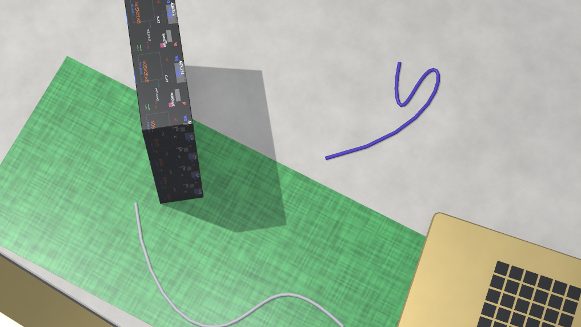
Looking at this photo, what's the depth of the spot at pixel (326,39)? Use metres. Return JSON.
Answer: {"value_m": 1.94}
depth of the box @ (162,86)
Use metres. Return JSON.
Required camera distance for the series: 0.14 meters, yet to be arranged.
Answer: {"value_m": 1.6}
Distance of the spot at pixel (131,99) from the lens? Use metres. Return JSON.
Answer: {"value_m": 1.9}
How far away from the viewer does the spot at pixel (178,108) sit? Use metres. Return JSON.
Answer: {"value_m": 1.59}
